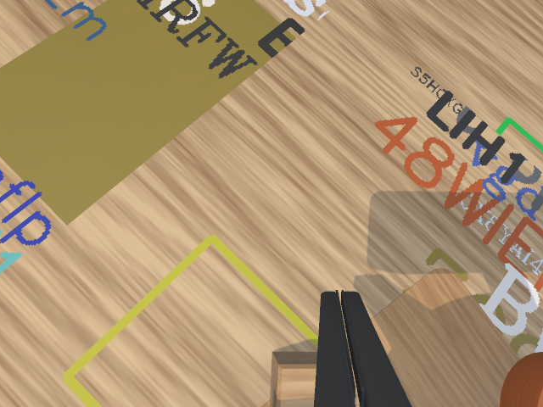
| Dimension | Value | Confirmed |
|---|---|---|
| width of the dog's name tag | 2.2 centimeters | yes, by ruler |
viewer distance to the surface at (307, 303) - 14.5 centimeters
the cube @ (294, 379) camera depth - 11.1 centimeters
